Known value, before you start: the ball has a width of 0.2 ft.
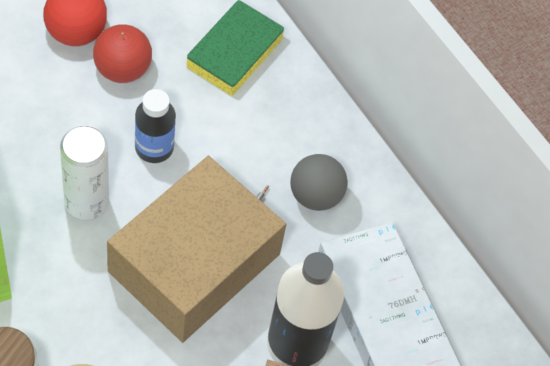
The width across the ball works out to 0.2 ft.
